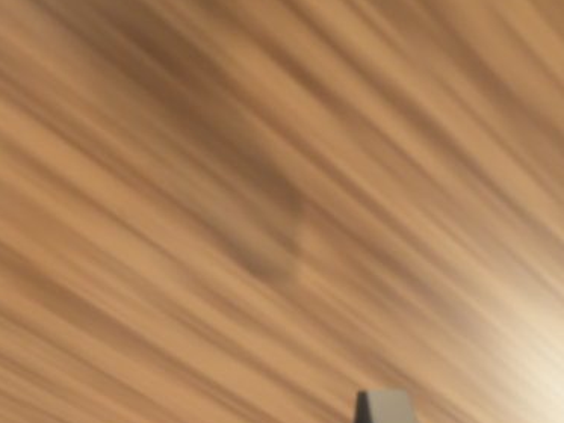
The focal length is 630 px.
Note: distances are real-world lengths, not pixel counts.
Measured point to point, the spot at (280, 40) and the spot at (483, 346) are 7.4 centimeters apart.
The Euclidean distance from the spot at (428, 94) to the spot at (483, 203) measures 2.3 centimeters.
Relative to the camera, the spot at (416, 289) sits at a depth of 11.8 centimeters.
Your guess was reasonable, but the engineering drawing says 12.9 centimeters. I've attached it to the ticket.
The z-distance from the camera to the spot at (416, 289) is 12.9 centimeters.
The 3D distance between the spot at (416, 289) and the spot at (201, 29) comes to 6.7 centimeters.
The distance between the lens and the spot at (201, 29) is 9.9 centimeters.
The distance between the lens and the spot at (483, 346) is 13.8 centimeters.
